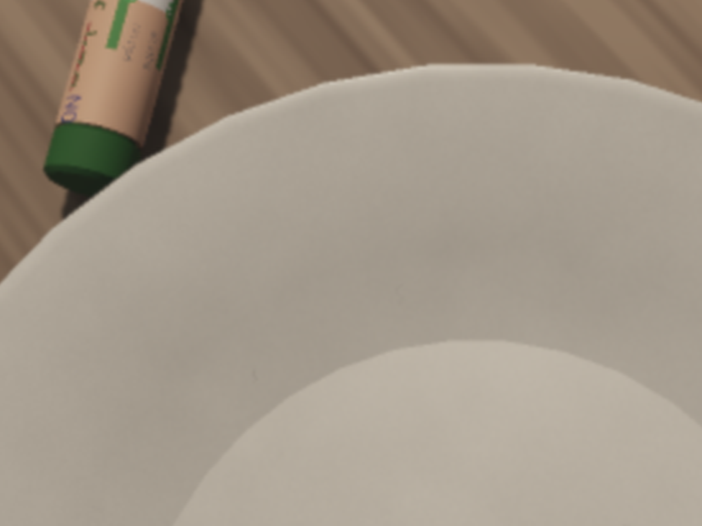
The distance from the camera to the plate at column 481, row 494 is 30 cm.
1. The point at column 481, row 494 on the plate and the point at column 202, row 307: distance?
roughly 7.1 cm
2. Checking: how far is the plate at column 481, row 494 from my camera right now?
30 cm
